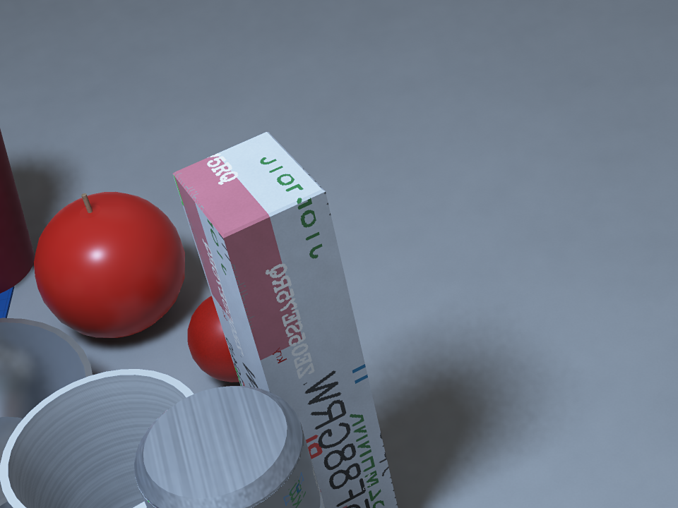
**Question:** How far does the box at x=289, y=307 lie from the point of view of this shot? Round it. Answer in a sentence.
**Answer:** The camera is 42 centimetres from the box at x=289, y=307.

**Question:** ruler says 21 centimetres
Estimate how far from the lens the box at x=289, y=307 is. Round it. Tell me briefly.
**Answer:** 21 centimetres, going by the figure you gave.

